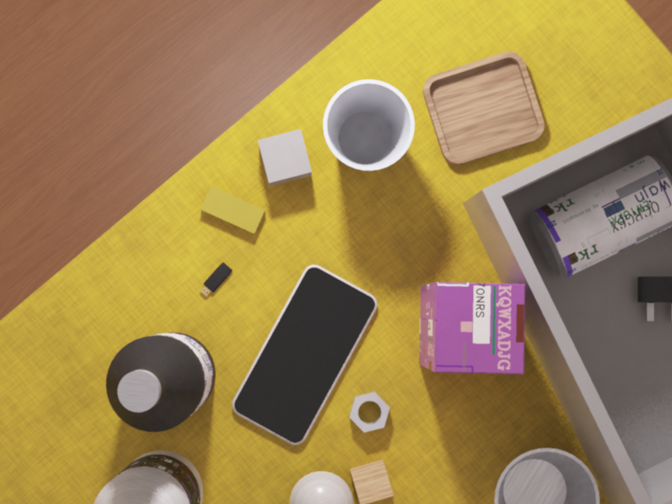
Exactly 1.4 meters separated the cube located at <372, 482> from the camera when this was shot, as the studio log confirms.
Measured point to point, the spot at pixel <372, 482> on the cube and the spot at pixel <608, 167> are 0.3 meters apart.
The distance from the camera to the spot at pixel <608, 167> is 1.4 meters.
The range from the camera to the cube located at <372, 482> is 1.4 meters.
